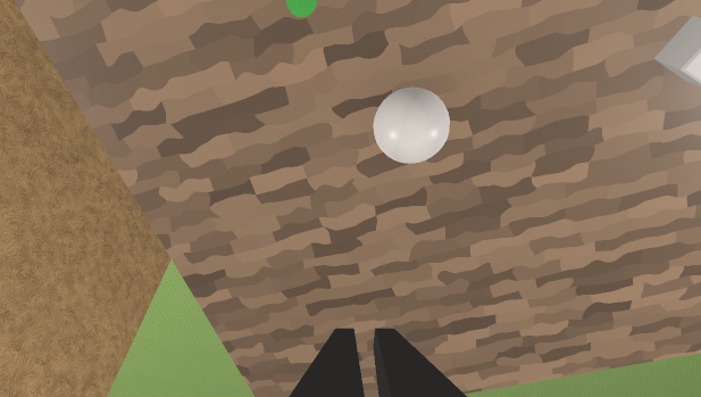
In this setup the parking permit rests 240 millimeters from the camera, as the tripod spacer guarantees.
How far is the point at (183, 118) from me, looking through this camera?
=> 371 millimeters.
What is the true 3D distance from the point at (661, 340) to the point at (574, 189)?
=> 234 millimeters.
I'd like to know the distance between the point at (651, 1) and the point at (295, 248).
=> 332 millimeters.
